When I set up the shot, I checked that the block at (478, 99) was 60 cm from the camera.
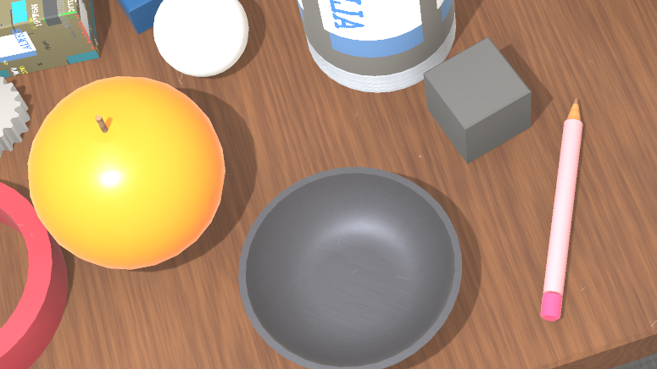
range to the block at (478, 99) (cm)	60
